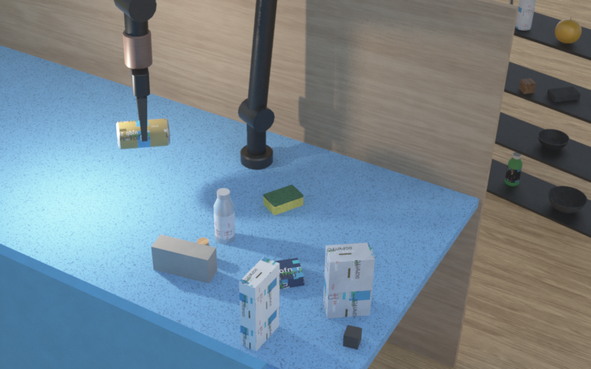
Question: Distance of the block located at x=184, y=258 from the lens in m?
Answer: approx. 1.93 m

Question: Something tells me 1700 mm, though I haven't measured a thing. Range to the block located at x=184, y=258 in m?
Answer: approx. 1.93 m

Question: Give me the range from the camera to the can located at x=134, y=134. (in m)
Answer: approx. 2.04 m

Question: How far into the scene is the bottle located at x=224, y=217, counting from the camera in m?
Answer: approx. 2.01 m

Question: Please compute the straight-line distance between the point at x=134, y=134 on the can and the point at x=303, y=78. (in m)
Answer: approx. 0.51 m

